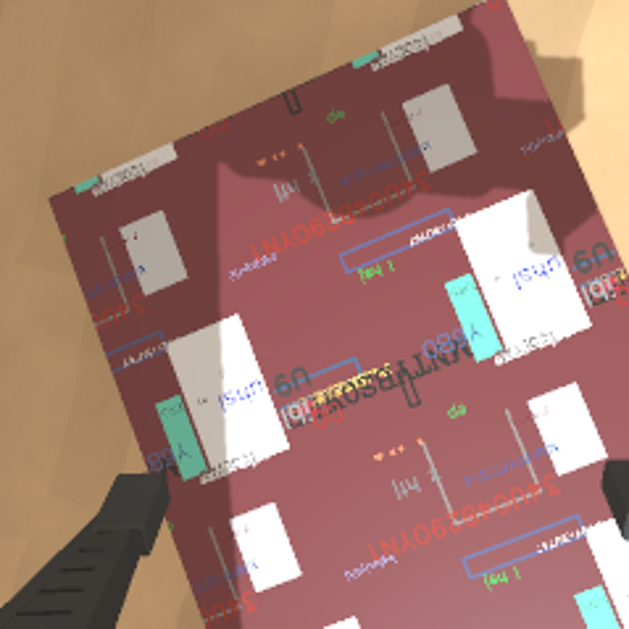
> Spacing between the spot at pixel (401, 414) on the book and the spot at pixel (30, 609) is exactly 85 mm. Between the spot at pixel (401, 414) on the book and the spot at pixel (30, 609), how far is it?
85 mm.
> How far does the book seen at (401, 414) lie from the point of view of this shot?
Around 152 mm.
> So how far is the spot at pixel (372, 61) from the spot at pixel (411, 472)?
Around 96 mm.
